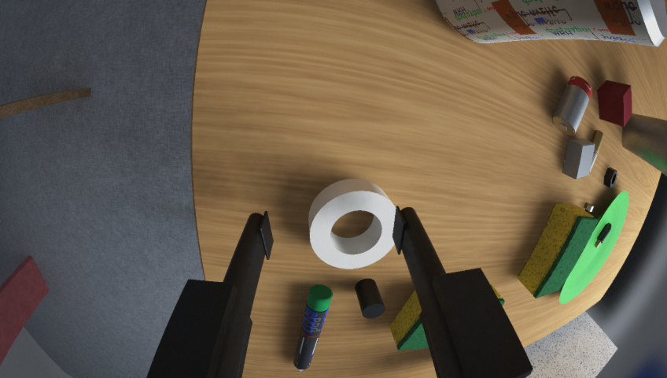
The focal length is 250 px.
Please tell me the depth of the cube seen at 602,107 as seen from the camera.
Looks like 15.3 centimeters.
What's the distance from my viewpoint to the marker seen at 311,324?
18.1 centimeters from the camera.
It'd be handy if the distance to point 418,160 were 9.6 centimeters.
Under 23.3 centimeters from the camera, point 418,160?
yes
